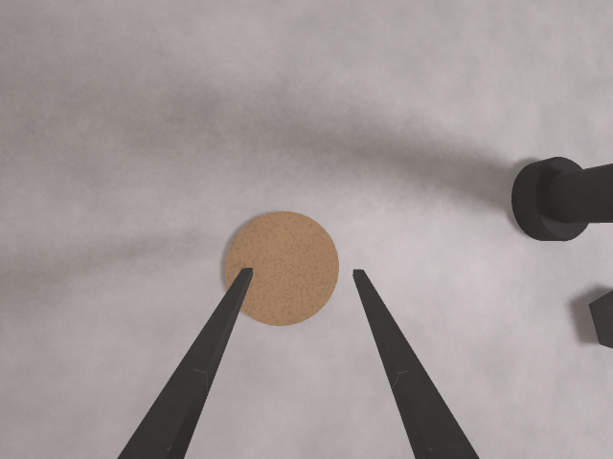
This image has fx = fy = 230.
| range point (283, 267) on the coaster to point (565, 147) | 35.7 centimetres |
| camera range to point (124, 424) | 16.1 centimetres |
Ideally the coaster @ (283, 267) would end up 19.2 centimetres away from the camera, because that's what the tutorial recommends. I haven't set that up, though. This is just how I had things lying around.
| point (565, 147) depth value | 26.6 centimetres |
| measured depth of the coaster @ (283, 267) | 18.5 centimetres |
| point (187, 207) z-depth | 17.4 centimetres |
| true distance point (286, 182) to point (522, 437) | 36.2 centimetres |
